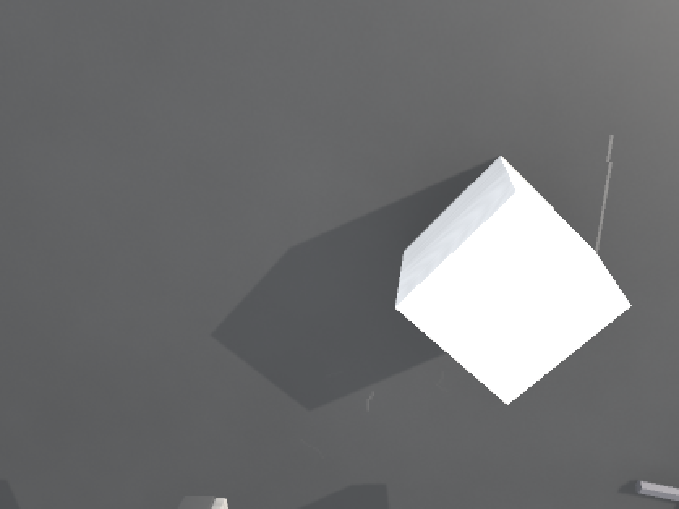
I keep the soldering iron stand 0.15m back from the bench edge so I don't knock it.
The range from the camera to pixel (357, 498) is 0.183m.
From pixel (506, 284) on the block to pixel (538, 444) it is 0.074m.
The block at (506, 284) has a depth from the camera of 0.116m.
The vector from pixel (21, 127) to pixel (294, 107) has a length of 0.066m.
